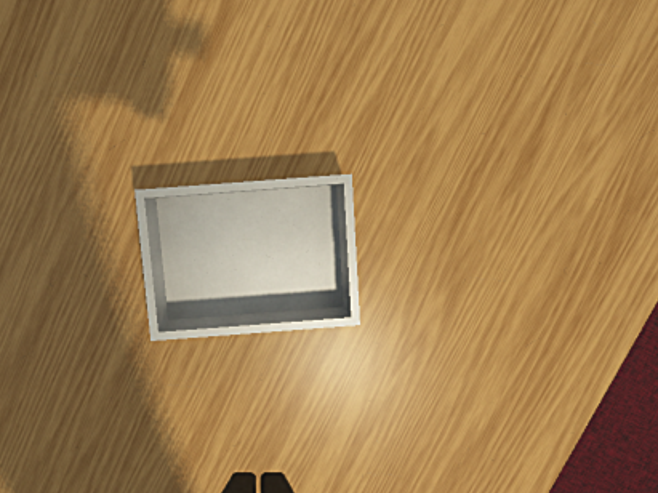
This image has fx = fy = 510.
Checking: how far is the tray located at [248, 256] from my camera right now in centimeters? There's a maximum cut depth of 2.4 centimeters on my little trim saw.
~36 centimeters
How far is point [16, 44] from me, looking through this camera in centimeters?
~33 centimeters
